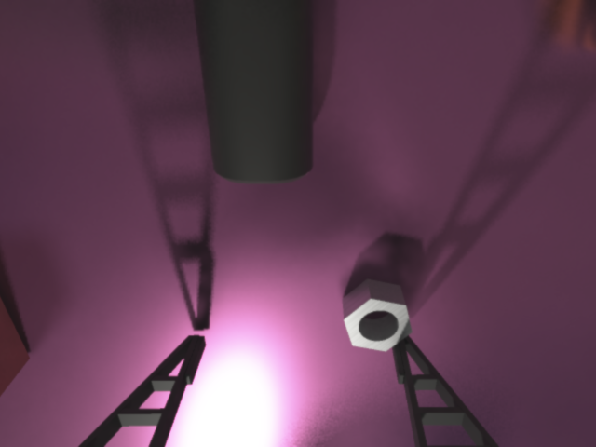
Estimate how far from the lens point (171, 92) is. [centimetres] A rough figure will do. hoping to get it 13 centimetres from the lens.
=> Its depth is about 11 centimetres.
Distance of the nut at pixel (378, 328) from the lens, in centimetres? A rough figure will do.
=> The depth is 14 centimetres.
